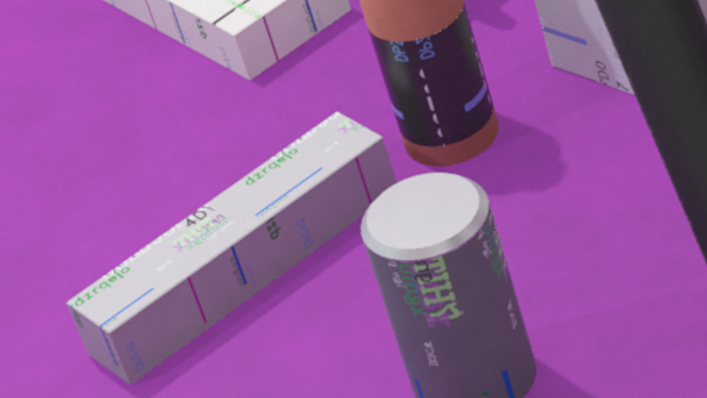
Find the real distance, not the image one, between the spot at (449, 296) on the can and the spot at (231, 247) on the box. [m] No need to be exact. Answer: approx. 0.2 m
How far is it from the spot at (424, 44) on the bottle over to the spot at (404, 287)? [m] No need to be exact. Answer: approx. 0.2 m
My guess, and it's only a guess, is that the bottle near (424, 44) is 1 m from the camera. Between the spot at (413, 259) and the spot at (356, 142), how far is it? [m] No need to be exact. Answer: approx. 0.2 m
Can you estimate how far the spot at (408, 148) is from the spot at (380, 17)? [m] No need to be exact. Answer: approx. 0.1 m
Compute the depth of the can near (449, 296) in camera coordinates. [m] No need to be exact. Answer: approx. 1.4 m
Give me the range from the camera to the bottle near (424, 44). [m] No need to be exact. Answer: approx. 1.6 m
